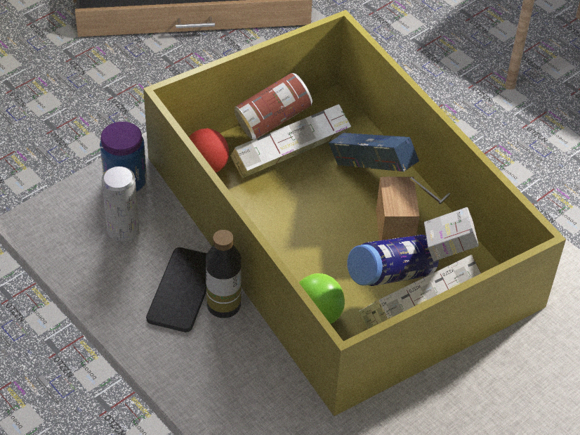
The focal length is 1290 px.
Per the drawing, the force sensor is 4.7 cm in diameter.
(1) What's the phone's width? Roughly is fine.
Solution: 7 cm
